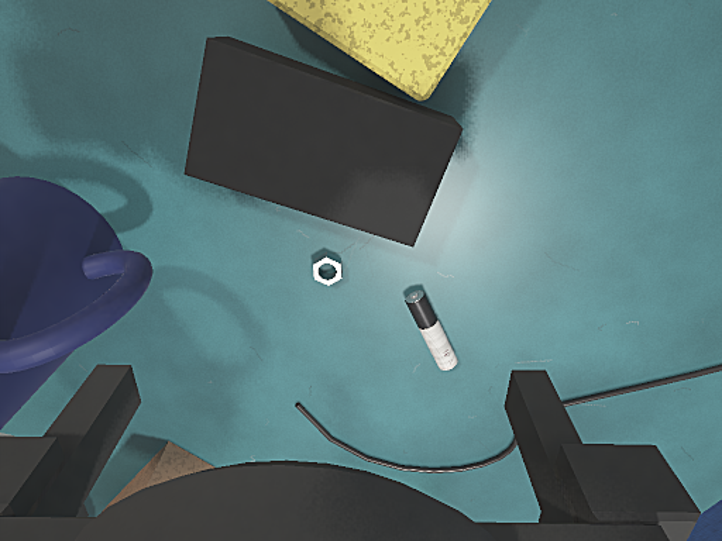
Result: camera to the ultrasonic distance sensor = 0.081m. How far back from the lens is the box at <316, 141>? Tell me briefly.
0.174m, roughly.
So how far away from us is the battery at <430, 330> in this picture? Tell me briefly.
It's roughly 0.232m from the lens.
